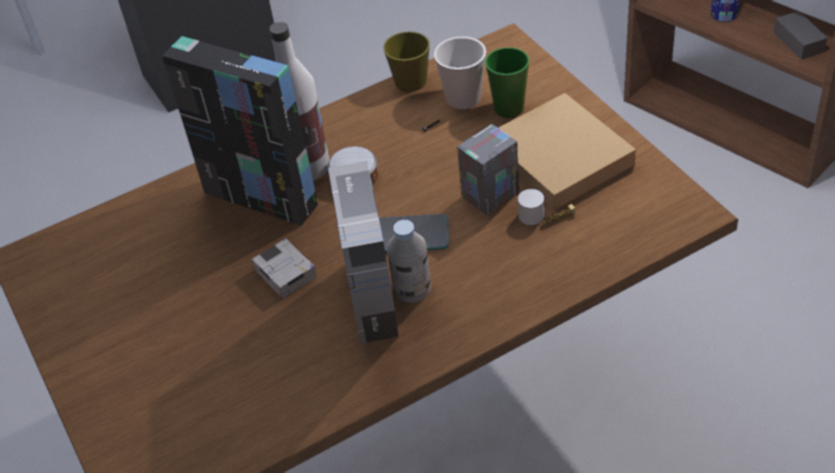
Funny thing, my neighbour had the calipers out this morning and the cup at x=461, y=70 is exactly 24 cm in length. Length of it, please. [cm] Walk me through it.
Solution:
Physical span = 24.0 cm (from the question)
So the length is 24.0 cm.
